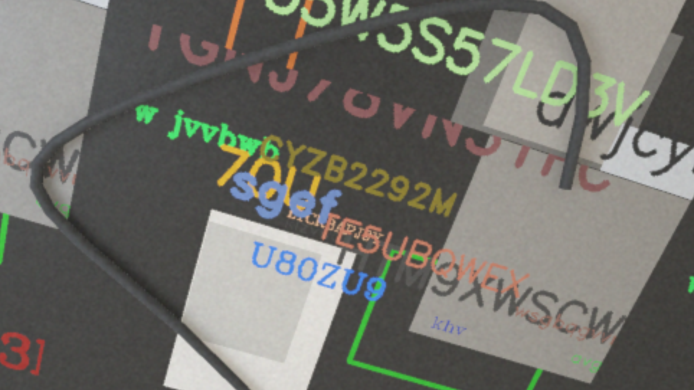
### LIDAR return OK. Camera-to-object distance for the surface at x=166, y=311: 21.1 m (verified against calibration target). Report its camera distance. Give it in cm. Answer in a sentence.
About 21.1 centimetres, going by the photo. Is 21.1 m a typo?

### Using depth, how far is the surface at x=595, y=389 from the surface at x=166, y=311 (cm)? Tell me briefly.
Approximately 17.5 centimetres.

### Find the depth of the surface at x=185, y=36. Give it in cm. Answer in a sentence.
It's 18.3 centimetres away.

